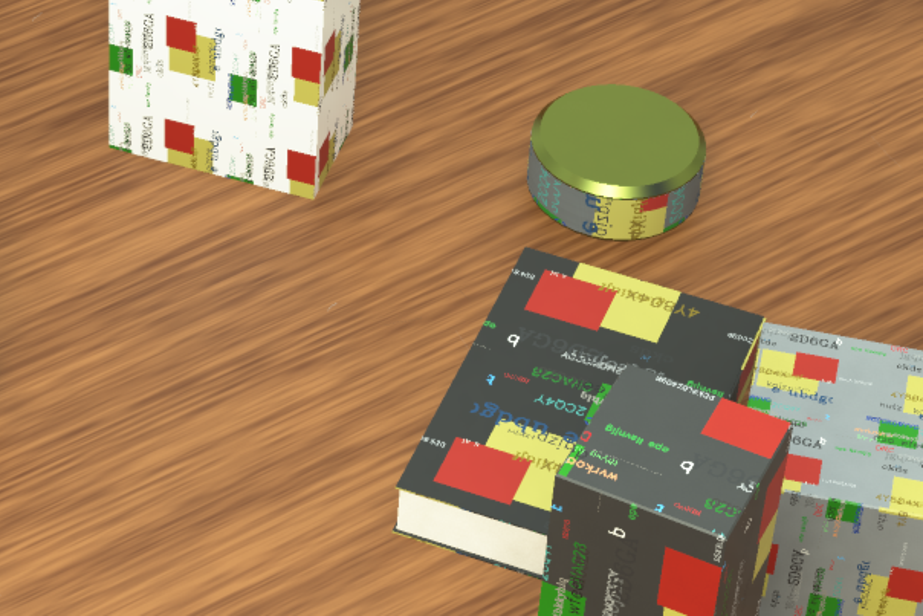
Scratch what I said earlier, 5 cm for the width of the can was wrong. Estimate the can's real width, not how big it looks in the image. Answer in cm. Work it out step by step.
Distance from the camera ≈ 167.4 cm
Opposite edges: (528, 152), (701, 173)
Size in the image = √((701 - 528)² + (173 - 152)²) = 174 px
Focal length ≈ 3480 px
Actual size = distance from the camera × size in the image / focal length = 167.4 × 174 / 3480 = 8.4 cm
